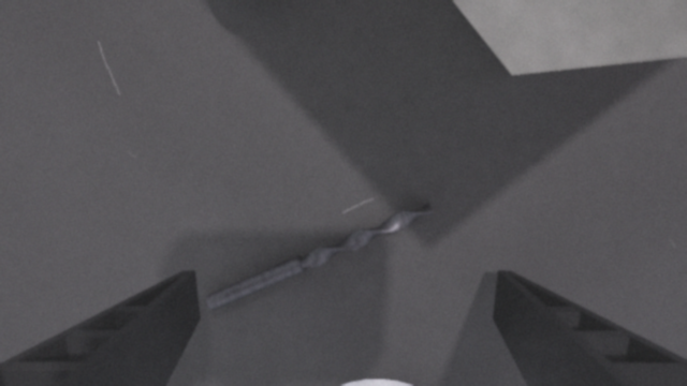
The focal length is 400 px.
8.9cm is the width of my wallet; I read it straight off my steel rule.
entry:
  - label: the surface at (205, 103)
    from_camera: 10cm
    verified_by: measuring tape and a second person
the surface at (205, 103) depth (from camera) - 10cm
